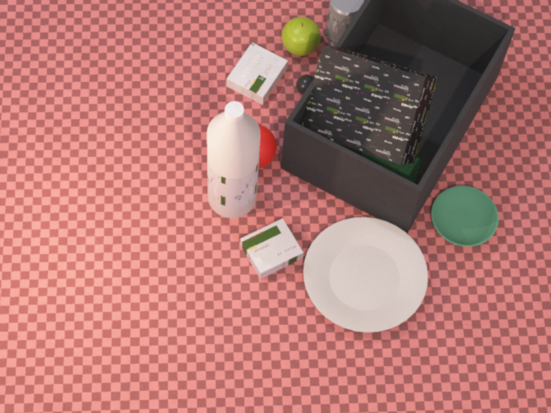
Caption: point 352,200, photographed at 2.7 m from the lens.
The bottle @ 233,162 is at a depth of 2.5 m.
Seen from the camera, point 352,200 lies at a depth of 2.7 m.
